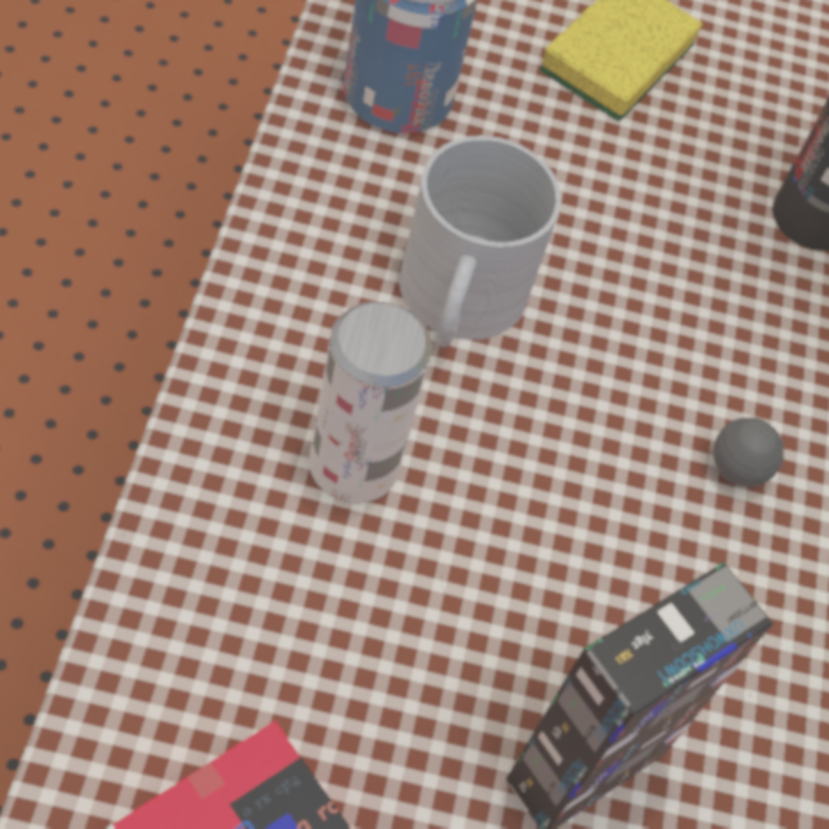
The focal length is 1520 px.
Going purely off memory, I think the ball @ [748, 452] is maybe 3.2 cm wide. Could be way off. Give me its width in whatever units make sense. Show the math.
Distance from the camera ≈ 91.2 cm
Endpoints: (713, 451), (784, 451)
Span in pixels = 784 - 713 = 71 px
Real span = distance from the camera × span in pixels / focal length = 91.2 × 71 / 1520 = 4.3 cm
